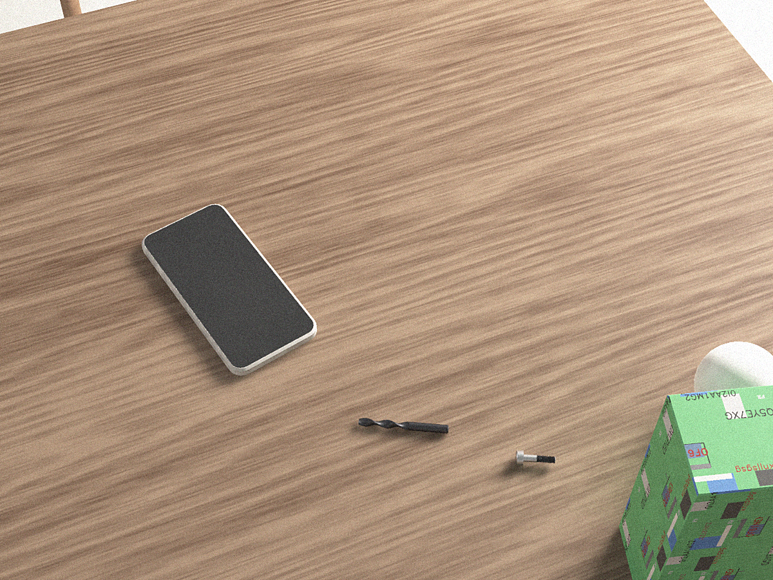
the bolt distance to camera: 81 centimetres
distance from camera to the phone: 88.5 centimetres
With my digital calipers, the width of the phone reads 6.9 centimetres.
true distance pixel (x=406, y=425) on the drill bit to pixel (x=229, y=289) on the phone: 16.3 centimetres
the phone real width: 6.9 centimetres
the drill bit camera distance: 82 centimetres
